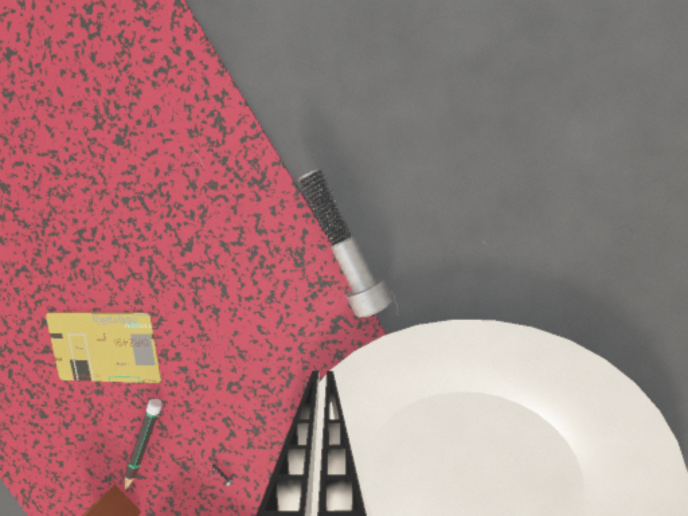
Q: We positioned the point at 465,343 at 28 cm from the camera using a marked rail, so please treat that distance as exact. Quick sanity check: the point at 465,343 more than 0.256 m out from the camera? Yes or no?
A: Yes
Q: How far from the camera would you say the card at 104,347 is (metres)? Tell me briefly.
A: The depth is 0.35 m.
